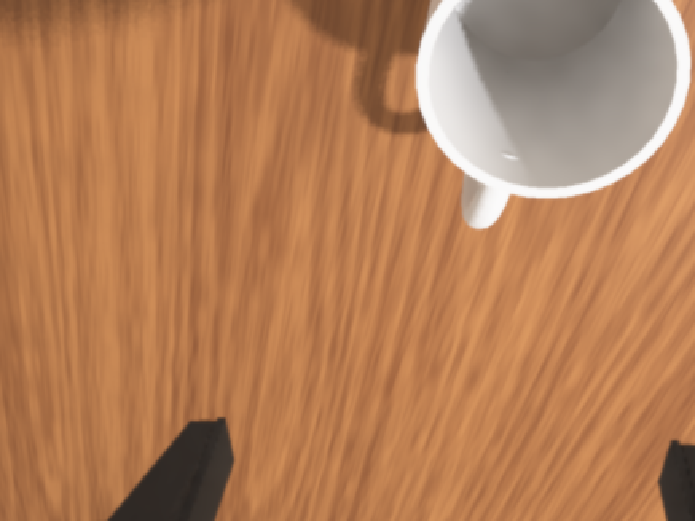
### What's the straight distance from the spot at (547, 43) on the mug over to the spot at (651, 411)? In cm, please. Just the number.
22.4

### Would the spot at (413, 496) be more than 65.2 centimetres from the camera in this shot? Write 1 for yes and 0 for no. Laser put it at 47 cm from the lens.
0

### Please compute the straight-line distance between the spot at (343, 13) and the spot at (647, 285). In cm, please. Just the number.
18.9

